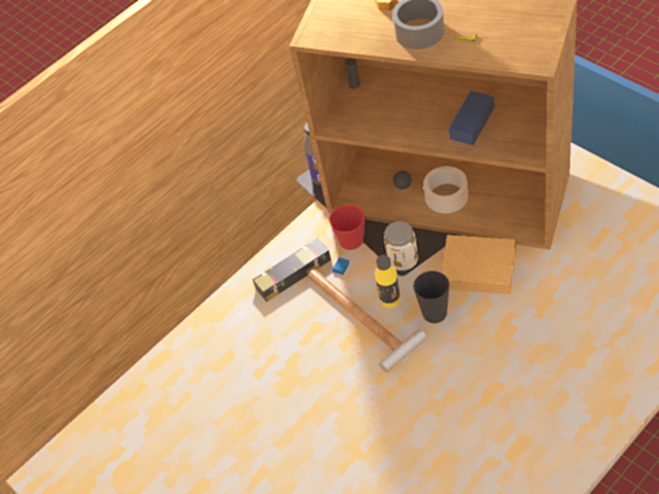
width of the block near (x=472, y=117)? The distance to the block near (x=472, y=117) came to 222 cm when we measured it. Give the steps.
Depth ≈ 222.0 cm, as given
Opposite edges: (459, 110), (484, 124)
Size in pixels = √((484 − 459)² + (124 − 110)²) = 29 px
Focal length ≈ 1100 px
Real size = depth × size in pixels ÷ focal length = 222.0 × 29 ÷ 1100 = 5.9 cm
